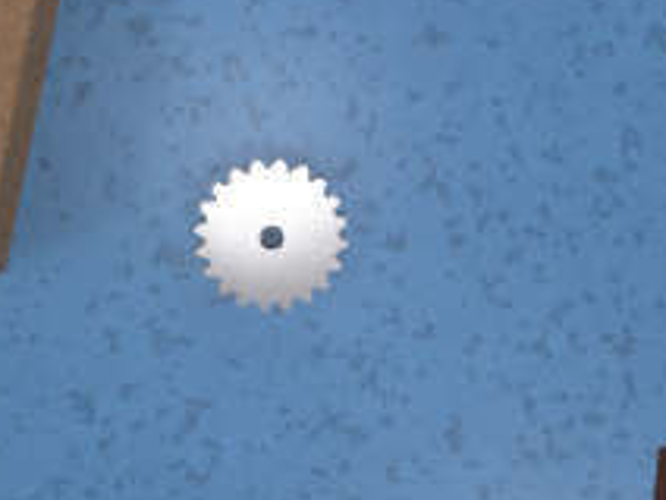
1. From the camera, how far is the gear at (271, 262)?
40.1cm.
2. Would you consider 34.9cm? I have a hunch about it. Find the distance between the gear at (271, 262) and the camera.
40.1cm.
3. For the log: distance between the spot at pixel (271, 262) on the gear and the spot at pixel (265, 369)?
4.1cm.
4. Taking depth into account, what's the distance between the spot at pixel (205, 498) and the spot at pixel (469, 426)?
9.7cm.
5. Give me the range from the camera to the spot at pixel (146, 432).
41.7cm.
